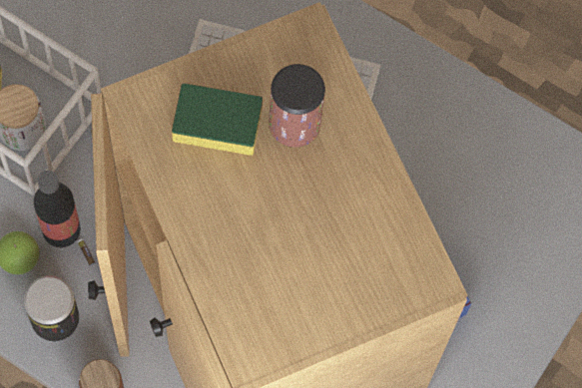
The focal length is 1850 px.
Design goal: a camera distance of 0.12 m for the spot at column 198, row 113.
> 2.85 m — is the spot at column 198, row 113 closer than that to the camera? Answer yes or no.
yes
